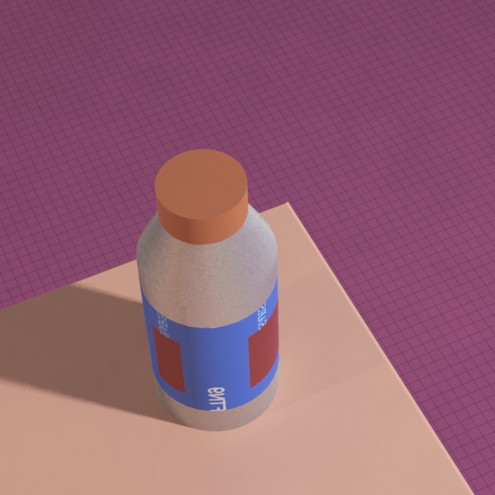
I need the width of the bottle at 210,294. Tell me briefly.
The physical width of the bottle at 210,294 comes out to 4.7cm.
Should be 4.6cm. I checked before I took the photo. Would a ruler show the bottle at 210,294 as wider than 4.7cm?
No.
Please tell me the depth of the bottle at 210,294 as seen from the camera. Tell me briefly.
In camera coordinates, the bottle at 210,294 has a depth of 44.1cm.
